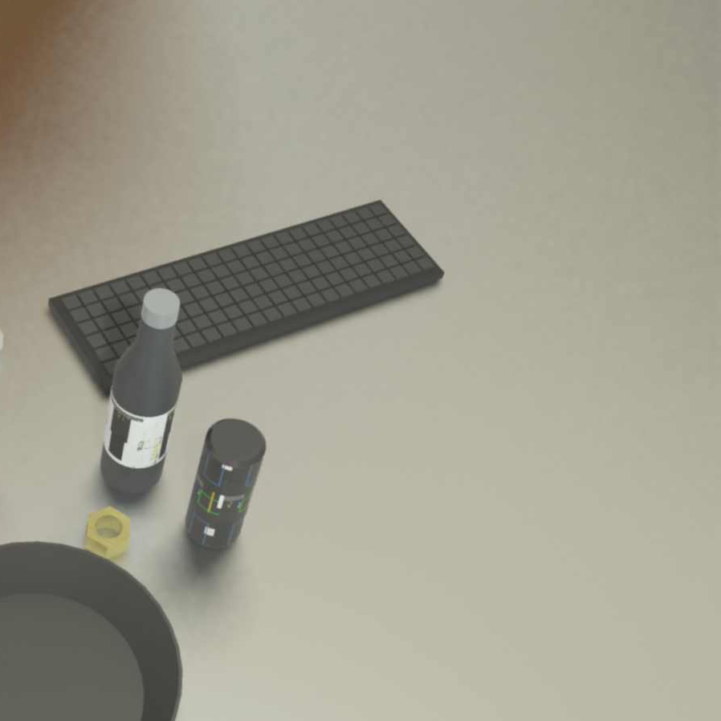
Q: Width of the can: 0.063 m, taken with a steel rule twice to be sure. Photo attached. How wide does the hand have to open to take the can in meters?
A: 0.063 m.
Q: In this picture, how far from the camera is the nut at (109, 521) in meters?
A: Around 1.448 m.
